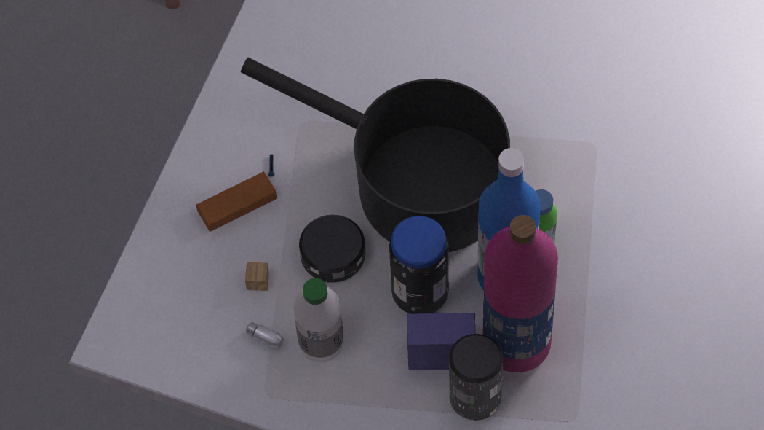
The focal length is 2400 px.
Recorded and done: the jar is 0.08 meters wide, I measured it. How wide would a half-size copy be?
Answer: 0.04 meters
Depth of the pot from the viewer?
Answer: 3.48 meters
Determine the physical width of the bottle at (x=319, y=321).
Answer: 0.06 meters
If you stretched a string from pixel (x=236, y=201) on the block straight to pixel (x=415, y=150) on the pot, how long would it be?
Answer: 0.27 meters
